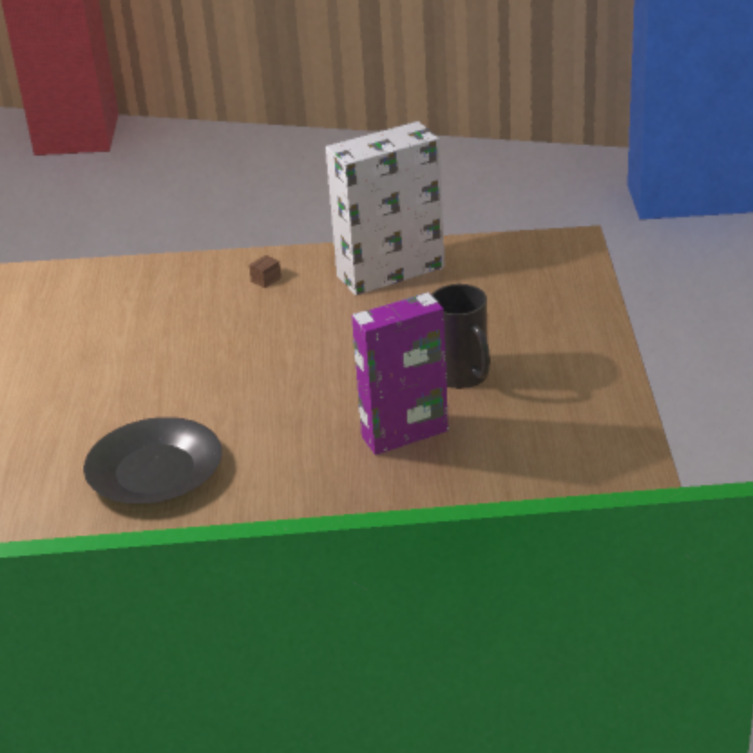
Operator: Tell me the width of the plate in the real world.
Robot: ~0.5 feet
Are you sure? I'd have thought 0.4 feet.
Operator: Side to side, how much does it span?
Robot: ~0.5 feet
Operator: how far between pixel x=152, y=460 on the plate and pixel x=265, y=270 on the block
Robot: ~1.3 feet
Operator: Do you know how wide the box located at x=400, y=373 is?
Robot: ~0.4 feet
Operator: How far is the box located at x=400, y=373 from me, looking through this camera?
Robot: ~5.9 feet
